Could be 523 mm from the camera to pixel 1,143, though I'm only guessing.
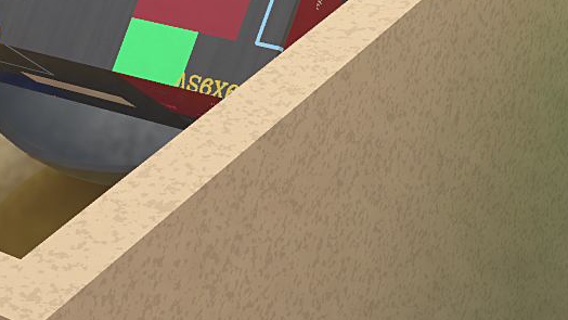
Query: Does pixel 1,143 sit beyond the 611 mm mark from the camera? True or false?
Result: false
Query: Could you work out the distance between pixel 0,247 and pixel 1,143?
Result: 52 mm
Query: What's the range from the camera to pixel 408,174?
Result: 323 mm
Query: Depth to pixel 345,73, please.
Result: 281 mm
